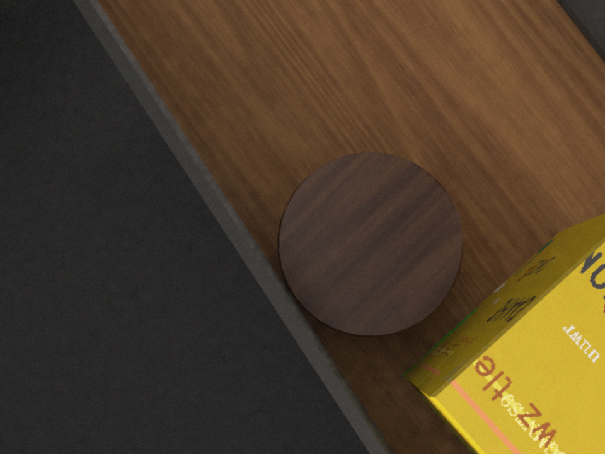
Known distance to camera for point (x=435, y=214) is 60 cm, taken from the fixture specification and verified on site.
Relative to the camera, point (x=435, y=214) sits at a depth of 60 cm.
